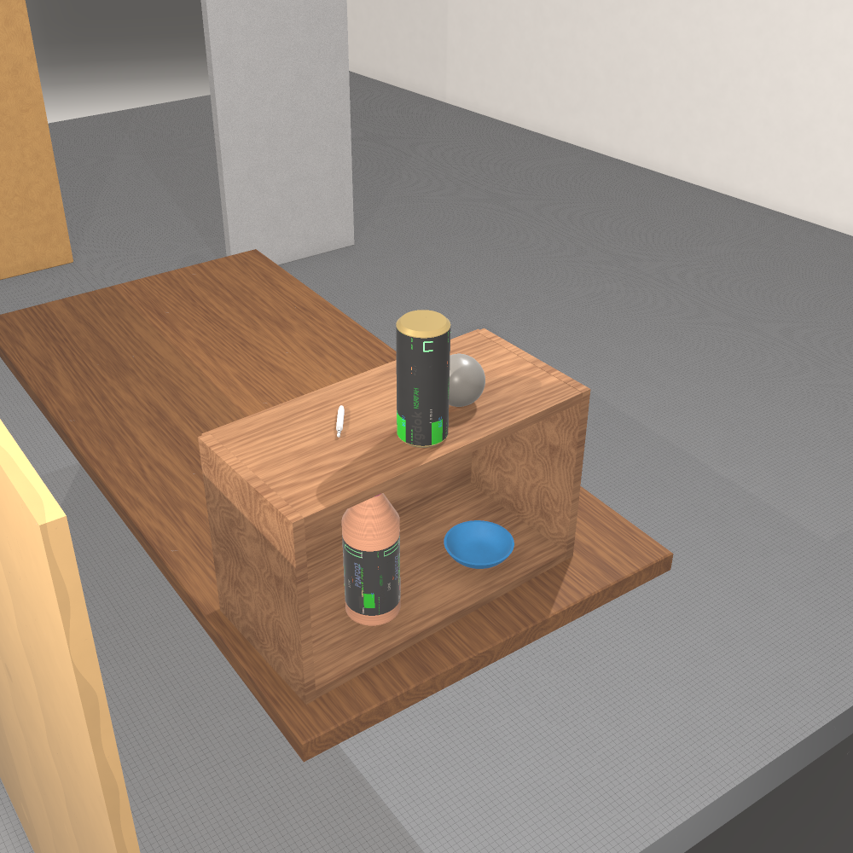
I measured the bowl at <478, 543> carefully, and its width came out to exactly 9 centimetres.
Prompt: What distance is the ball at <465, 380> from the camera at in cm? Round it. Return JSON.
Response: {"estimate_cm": 123}

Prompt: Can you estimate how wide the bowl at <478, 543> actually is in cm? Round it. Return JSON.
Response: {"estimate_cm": 9}

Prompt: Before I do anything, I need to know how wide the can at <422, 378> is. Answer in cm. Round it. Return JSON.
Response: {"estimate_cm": 6}

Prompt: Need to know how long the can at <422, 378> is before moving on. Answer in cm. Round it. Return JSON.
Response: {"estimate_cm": 15}

